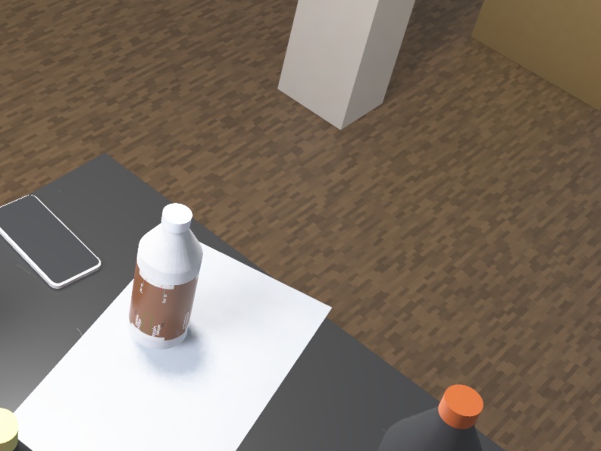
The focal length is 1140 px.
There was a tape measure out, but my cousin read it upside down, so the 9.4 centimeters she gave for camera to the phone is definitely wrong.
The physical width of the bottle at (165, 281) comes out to 6.6 centimeters.
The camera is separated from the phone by 134.1 centimeters.
